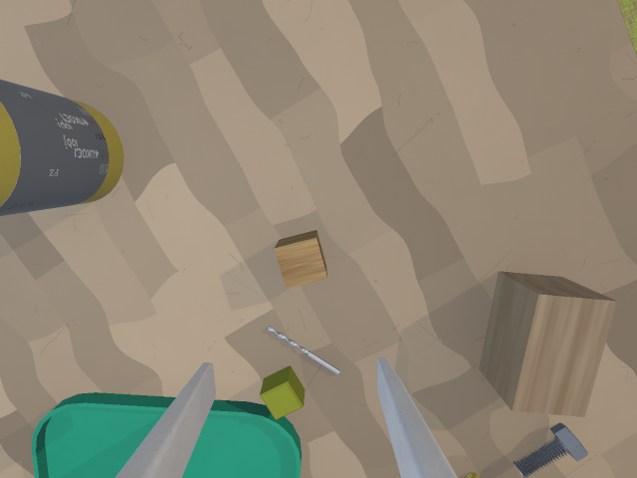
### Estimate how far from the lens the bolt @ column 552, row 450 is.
22.8 centimetres

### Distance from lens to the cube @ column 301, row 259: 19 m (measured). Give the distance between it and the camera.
About 19 centimetres, going by the photo. Is 19 m a typo?

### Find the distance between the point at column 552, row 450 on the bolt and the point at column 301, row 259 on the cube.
21.3 centimetres

